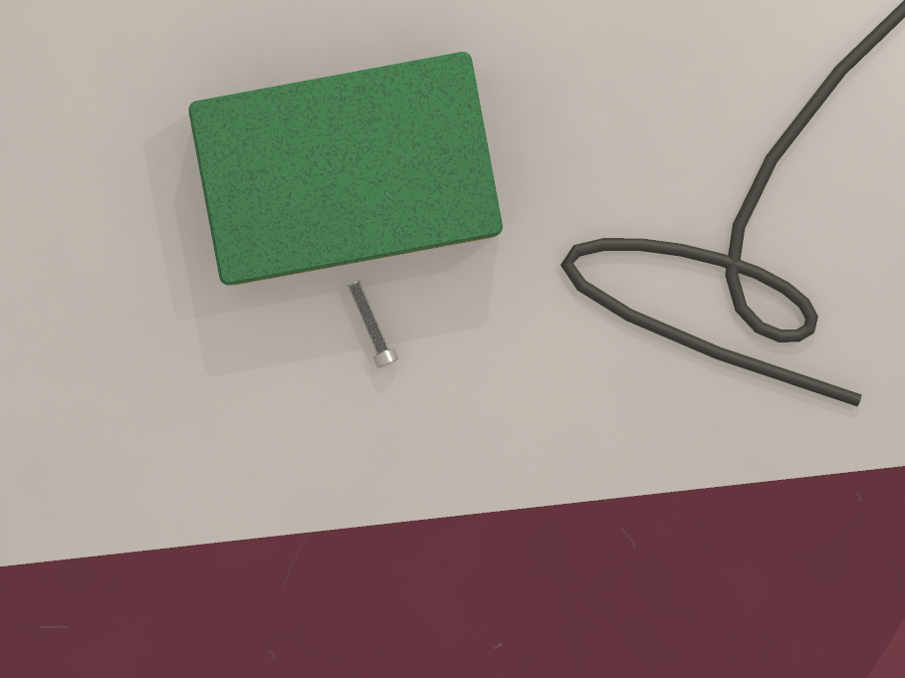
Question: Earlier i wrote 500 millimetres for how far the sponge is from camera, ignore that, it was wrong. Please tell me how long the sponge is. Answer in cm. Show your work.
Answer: Distance from the camera ≈ 76.8 cm
Endpoints: (204, 194), (486, 142)
Span in pixels = sqrt((486 - 204)^2 + (194 - 142)^2) = 287 px
Focal length ≈ 2400 px
Physical span = distance from the camera * span in pixels / focal length = 76.8 * 287 / 2400 = 9.2 cm
